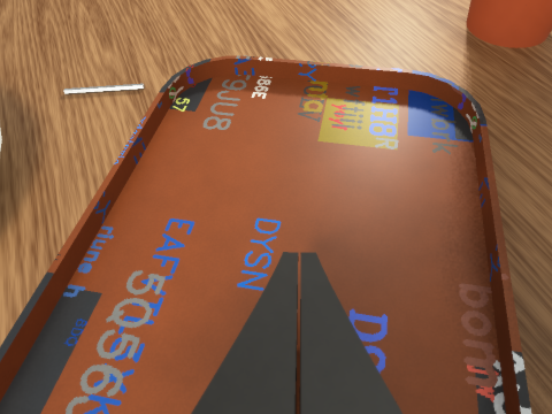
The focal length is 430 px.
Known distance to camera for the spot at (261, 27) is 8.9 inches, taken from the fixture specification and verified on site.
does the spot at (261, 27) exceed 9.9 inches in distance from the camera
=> No.
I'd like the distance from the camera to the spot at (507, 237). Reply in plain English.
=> 5.3 inches from the camera.
